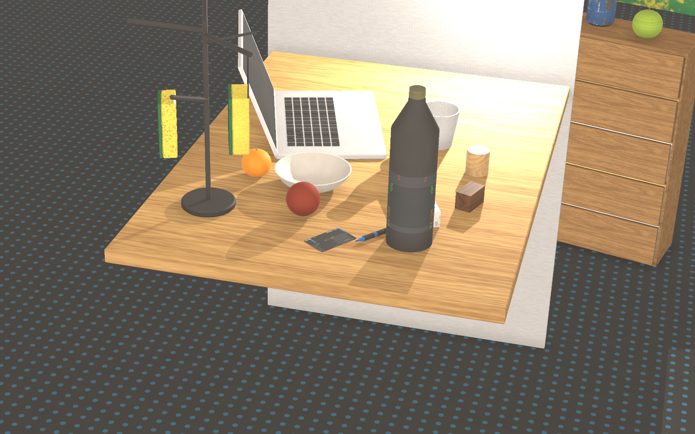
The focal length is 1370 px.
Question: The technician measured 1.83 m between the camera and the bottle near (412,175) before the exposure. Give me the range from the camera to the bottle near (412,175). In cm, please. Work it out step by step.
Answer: Depth = 183.0 cm (your figure)
Answer: 183.0 cm
